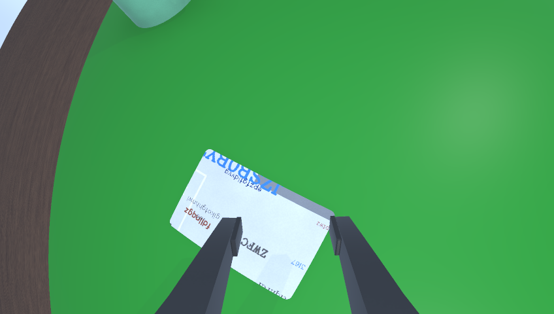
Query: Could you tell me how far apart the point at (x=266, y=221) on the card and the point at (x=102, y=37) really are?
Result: 0.263 m
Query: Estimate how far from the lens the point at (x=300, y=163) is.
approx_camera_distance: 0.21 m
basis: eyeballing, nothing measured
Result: 0.146 m
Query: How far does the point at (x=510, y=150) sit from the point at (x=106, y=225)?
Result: 0.28 m
